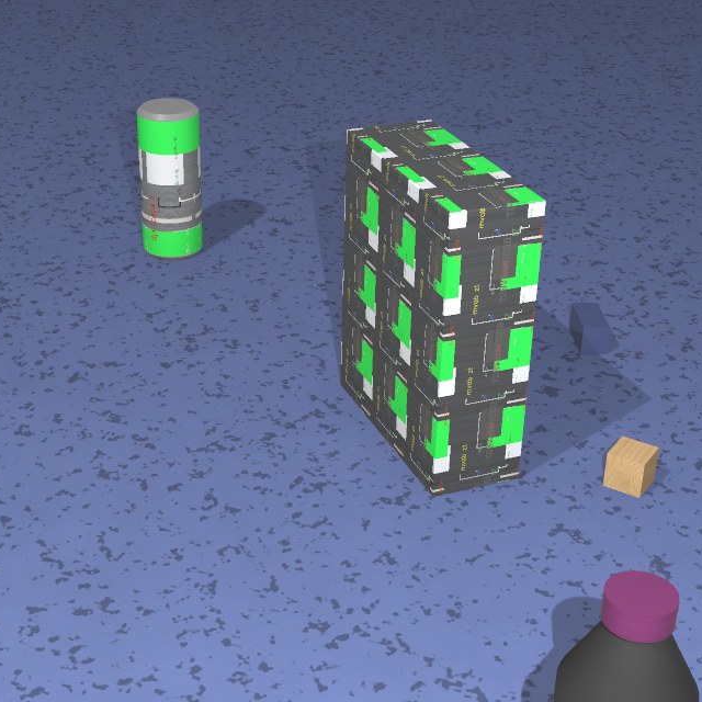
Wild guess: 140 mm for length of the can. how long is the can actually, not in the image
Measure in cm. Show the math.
Depth ~ 119.7 cm
Endpoints: (167, 98), (172, 259)
Apparent size = sqrt((172 - 167)**2 + (259 - 98)**2) = 161 px
Focal length ~ 1380 px
Actual size = depth * apparent size / focal length = 119.7 * 161 / 1380 = 14.0 cm
